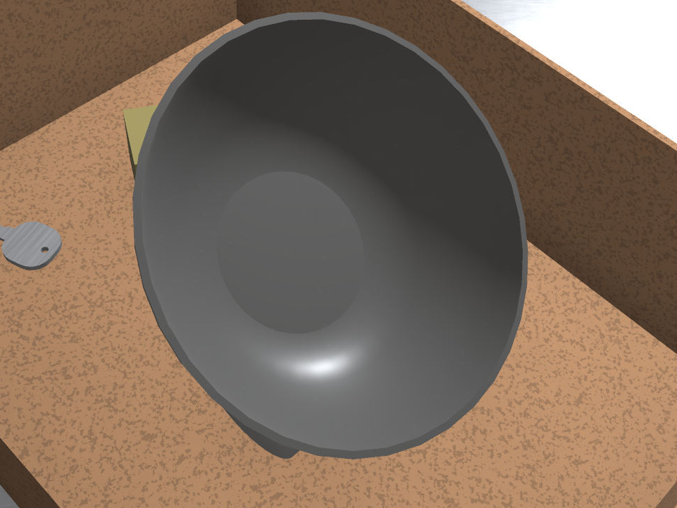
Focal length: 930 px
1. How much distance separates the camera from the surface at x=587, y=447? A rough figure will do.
Roughly 46 centimeters.
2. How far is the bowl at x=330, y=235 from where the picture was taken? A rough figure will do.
41 centimeters from the camera.
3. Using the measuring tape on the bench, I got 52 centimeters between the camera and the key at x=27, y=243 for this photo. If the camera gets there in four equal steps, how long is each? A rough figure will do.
Going by the figure you gave, it's 13 centimeters.
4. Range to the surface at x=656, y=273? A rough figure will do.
That's 49 centimeters.
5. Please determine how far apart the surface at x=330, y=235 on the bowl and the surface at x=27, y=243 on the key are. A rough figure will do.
I get 19 centimeters.
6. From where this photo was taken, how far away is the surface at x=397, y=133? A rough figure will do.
The camera is 43 centimeters from the surface at x=397, y=133.
